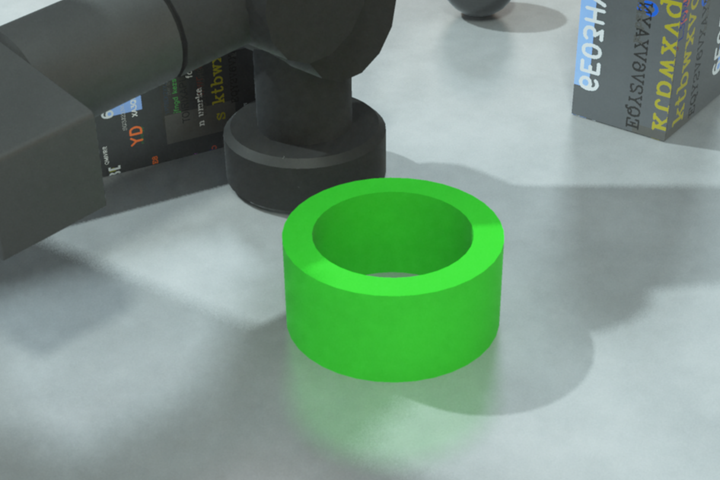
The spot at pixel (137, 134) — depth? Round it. 74 cm
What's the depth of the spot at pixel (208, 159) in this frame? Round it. 76 cm
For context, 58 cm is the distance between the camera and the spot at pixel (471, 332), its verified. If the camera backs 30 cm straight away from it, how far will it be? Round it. 88 cm
